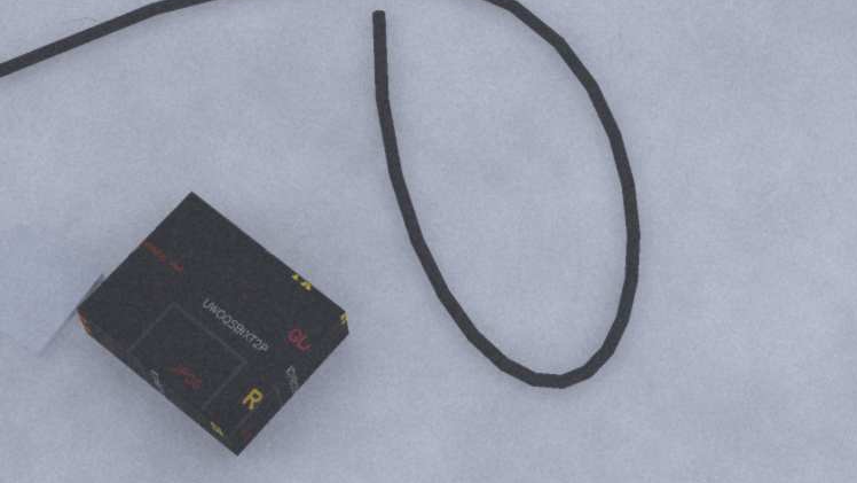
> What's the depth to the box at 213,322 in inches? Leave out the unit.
36.6
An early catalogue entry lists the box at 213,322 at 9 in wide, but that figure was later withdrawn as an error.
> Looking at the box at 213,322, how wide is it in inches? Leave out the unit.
3.9
